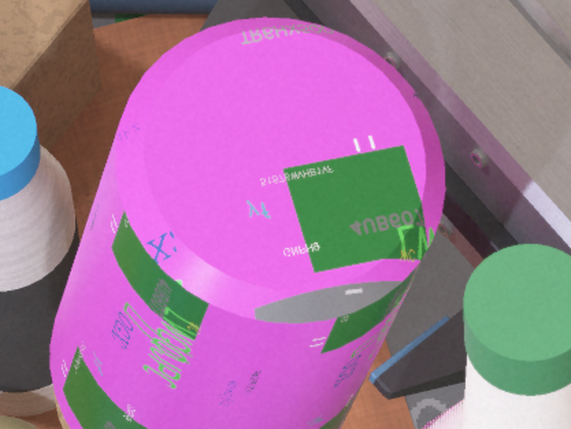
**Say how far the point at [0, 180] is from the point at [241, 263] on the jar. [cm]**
About 17.2 cm.

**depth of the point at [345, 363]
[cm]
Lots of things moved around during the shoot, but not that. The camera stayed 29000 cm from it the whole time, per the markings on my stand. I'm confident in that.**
About 123.6 cm, going by the photo. Is 29000 cm a typo?

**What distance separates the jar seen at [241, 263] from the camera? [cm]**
Roughly 119.2 cm.

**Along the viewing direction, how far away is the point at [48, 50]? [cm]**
It's roughly 145.7 cm from the lens.

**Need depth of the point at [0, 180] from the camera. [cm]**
134.9 cm, roughly.

